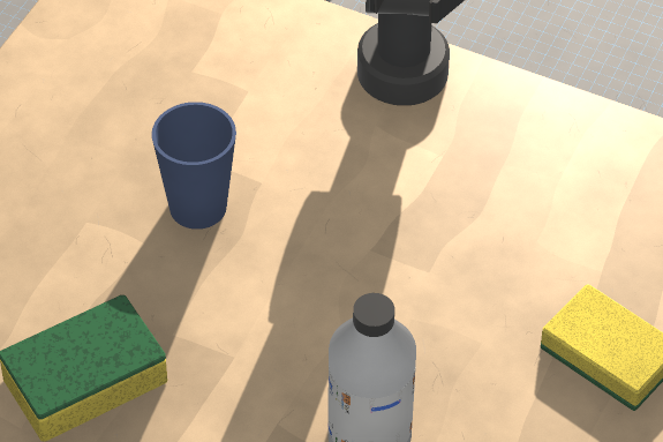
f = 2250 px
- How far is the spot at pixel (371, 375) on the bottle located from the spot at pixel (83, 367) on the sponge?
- 0.24 m
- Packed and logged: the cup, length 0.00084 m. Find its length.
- Roughly 0.11 m. The 0.00084 m figure must have the wrong number or unit.
